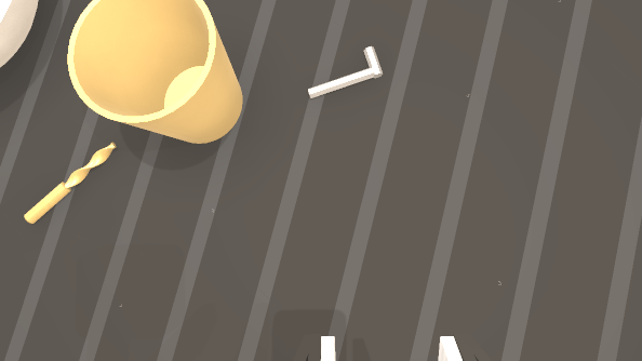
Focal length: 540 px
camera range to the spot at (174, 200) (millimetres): 317
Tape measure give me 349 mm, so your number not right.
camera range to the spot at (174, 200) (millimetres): 349
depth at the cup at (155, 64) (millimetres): 339
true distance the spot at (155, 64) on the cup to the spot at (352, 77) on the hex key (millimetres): 124
